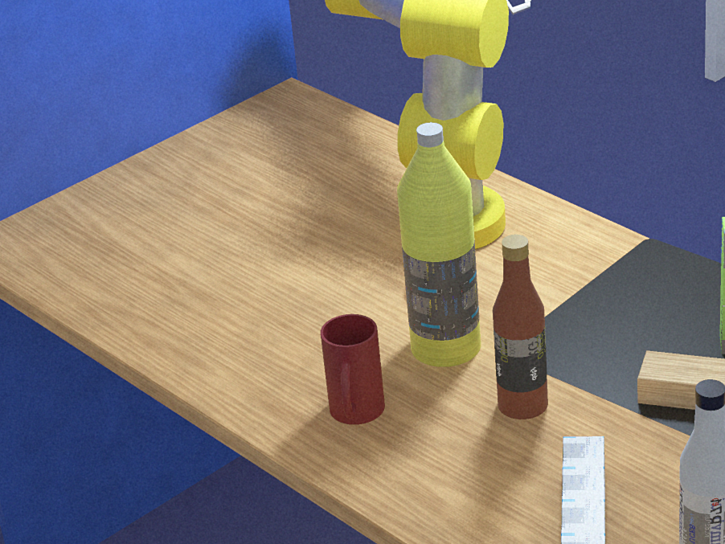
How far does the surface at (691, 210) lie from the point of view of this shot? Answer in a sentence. The distance from the camera to the surface at (691, 210) is 3.87 meters.
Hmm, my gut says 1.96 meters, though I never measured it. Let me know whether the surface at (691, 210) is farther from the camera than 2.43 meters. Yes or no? Yes.
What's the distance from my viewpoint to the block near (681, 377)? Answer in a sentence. Measured from the camera, the block near (681, 377) is 2.31 meters away.
